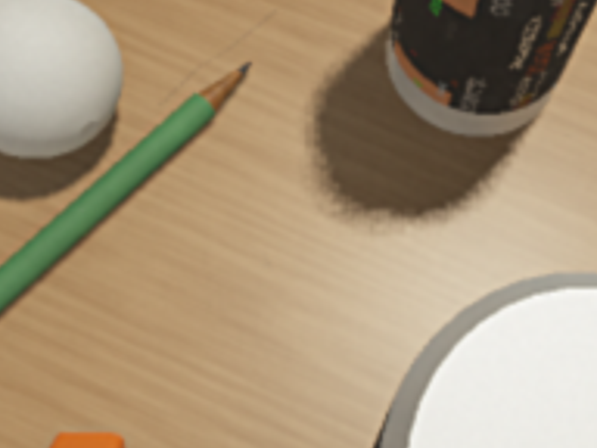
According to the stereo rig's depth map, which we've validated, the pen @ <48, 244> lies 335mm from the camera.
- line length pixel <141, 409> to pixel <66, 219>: 64mm
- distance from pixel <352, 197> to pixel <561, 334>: 169mm
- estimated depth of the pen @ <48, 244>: 335mm
